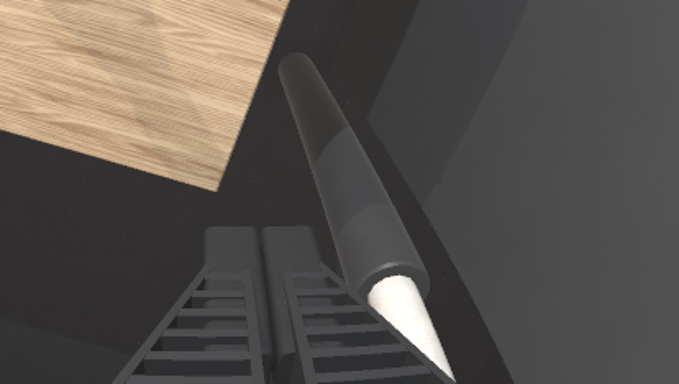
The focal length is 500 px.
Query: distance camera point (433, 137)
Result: 70.1 cm.
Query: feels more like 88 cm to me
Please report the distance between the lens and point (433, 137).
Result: 70.1 cm.
